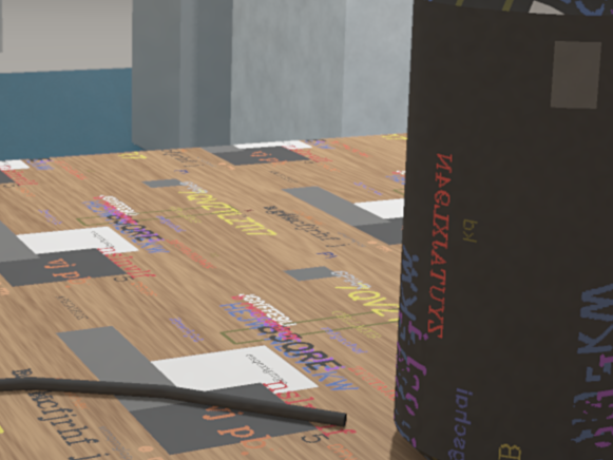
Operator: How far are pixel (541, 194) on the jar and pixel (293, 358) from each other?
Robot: Roughly 133 mm
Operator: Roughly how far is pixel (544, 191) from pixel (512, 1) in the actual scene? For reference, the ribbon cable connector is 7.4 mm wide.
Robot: Roughly 44 mm
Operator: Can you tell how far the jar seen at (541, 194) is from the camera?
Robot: Roughly 320 mm
